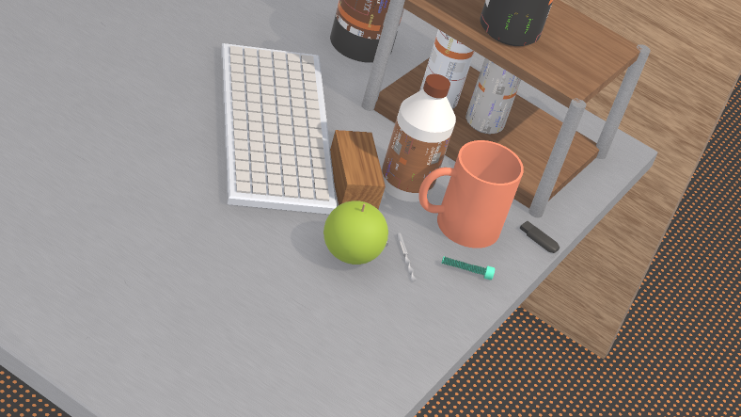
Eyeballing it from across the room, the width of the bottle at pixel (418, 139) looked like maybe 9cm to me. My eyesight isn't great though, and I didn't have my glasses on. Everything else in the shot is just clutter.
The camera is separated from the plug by 188cm.
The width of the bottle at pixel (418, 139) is 7cm.
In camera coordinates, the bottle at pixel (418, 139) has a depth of 182cm.
